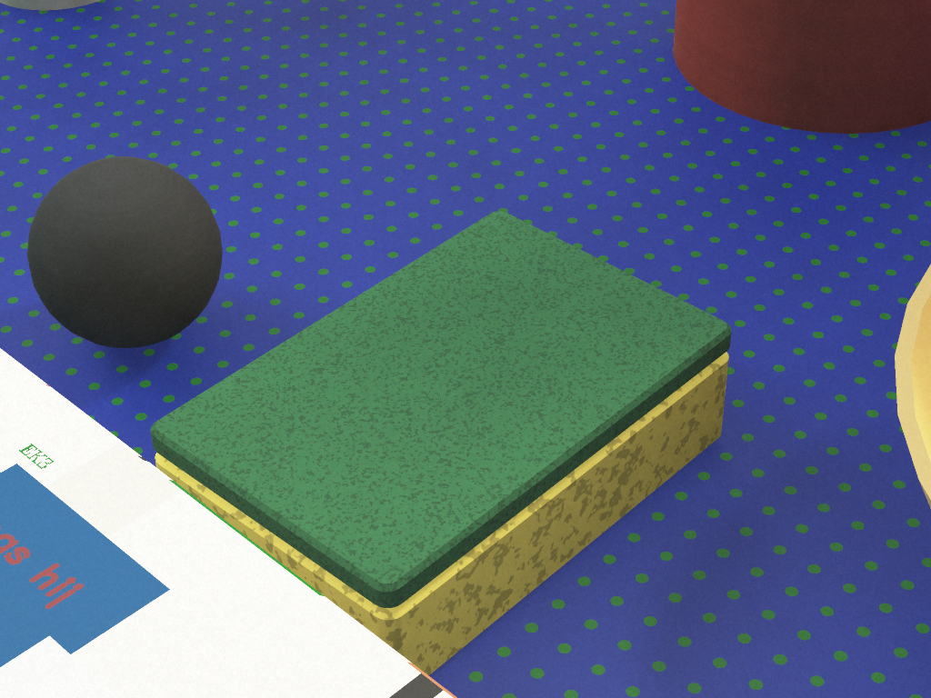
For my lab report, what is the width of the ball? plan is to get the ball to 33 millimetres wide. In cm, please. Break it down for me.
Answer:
Distance ~ 39.0 cm
Opposite edges: (56, 184), (193, 320)
Size in the image = sqrt((193 - 56)**2 + (320 - 184)**2) = 193 px
Focal length ~ 1770 px
Real size = distance * size in the image / focal length = 39.0 * 193 / 1770 = 4.3 cm
